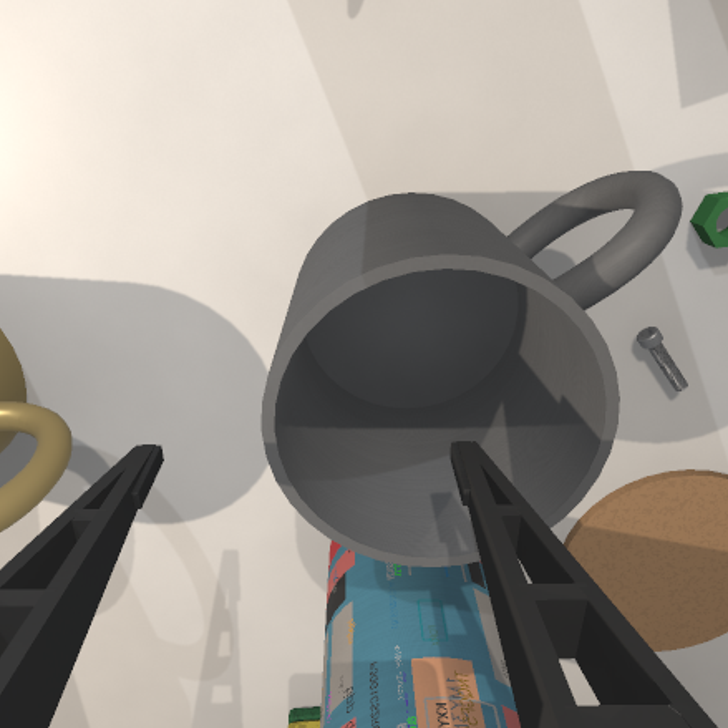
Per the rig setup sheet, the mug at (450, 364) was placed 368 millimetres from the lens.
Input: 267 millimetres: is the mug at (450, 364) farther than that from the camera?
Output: yes
